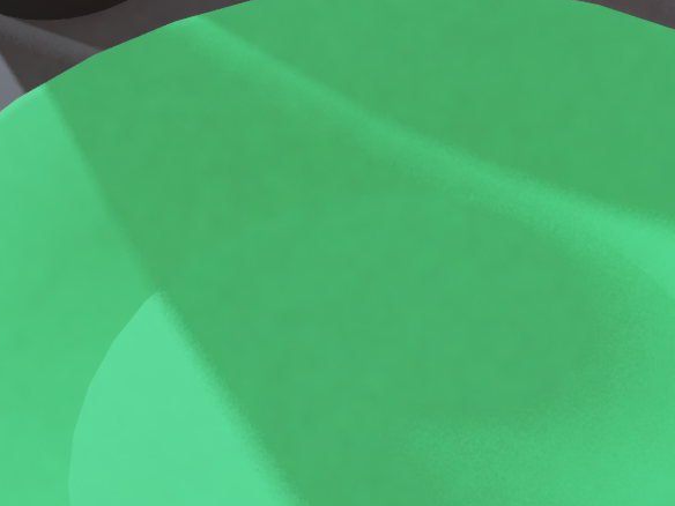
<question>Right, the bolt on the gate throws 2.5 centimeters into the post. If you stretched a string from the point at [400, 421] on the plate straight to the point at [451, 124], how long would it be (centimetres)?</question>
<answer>8 centimeters.</answer>
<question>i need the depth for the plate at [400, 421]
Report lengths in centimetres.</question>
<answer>30 centimeters.</answer>
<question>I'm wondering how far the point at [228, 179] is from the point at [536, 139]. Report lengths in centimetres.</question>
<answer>7 centimeters.</answer>
